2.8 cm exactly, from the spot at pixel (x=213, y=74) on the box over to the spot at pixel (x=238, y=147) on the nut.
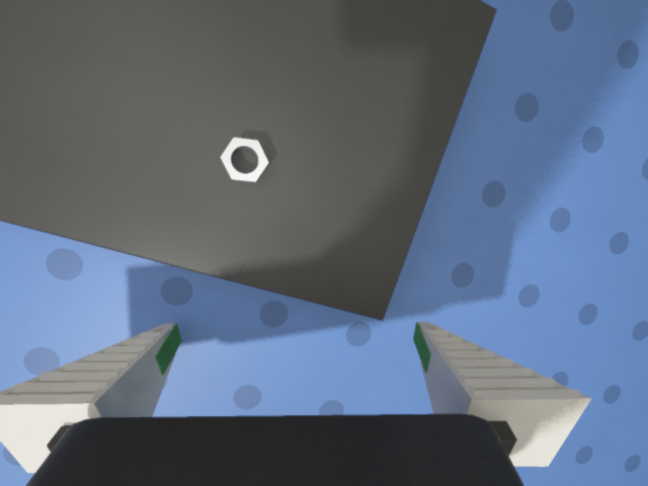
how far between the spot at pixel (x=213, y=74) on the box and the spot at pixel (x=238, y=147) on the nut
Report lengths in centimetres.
2.8
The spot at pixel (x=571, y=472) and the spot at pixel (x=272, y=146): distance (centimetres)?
30.4
